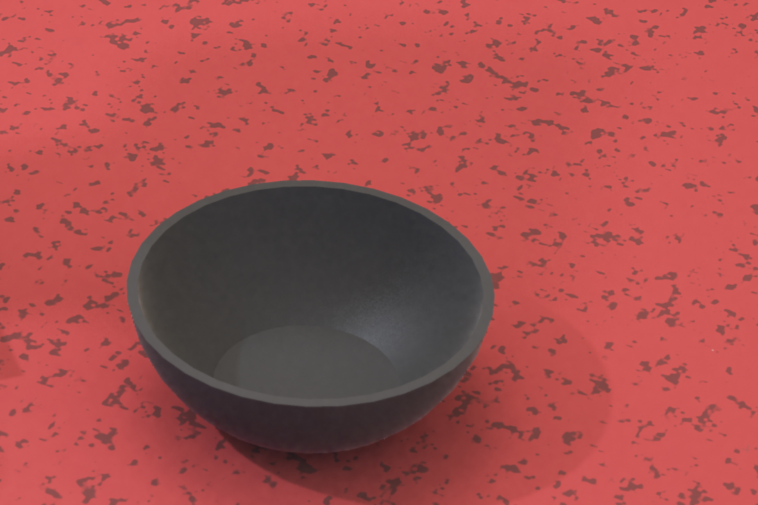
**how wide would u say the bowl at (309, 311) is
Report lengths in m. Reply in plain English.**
Looks like 0.096 m.

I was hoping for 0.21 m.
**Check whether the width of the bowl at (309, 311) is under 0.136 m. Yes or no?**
Yes.

